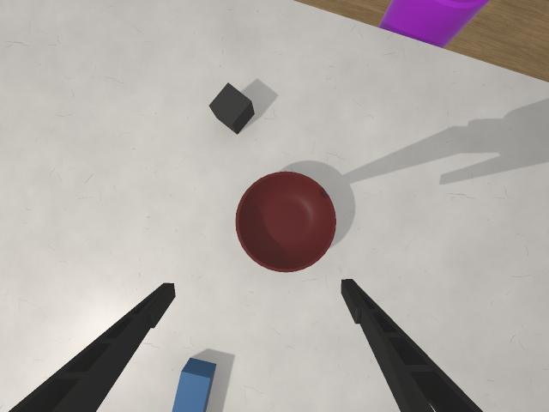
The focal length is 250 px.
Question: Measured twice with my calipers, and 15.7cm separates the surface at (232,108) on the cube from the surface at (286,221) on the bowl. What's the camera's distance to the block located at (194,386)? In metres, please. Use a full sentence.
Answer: Relative to the camera, the block located at (194,386) sits at a depth of 0.293 m.

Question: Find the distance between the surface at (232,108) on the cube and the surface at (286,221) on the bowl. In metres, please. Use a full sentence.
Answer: Measured in 3D, the distance from the surface at (232,108) on the cube to the surface at (286,221) on the bowl is 0.157 m.

